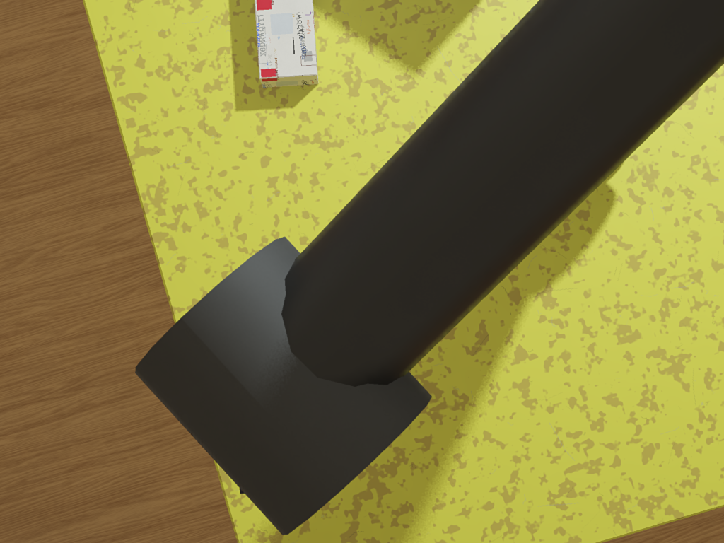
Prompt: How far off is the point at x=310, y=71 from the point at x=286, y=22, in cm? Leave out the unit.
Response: 4.5

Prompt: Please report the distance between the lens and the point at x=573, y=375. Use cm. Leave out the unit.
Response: 113.6

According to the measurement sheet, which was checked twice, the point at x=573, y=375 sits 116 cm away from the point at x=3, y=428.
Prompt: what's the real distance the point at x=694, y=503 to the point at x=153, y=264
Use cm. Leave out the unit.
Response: 111.1

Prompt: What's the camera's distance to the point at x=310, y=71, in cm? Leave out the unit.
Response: 110.8

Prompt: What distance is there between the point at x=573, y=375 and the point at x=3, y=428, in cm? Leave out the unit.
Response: 116

